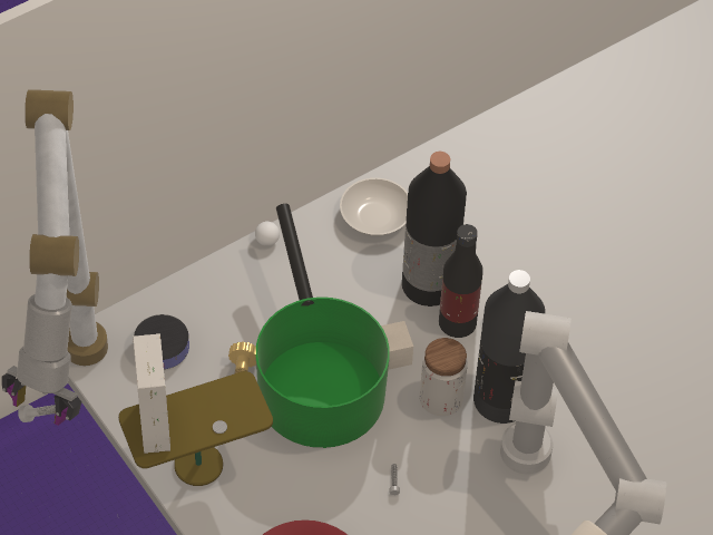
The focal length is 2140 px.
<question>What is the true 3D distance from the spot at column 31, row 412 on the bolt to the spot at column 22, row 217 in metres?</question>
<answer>0.78</answer>
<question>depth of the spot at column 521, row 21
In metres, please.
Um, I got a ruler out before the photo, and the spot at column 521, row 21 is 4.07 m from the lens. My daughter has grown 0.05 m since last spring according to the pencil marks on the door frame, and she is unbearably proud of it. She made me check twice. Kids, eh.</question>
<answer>4.07</answer>
